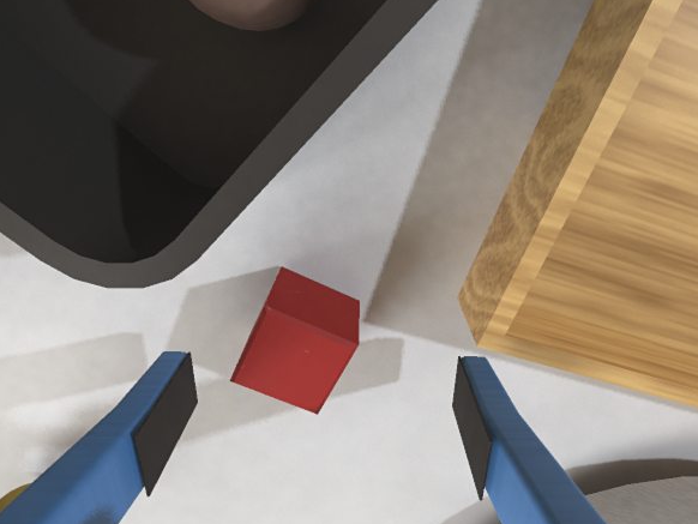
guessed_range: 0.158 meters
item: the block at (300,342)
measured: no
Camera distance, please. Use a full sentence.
The range from the camera to the block at (300,342) is 0.137 meters.
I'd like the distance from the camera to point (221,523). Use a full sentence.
Measured from the camera, point (221,523) is 0.222 meters away.
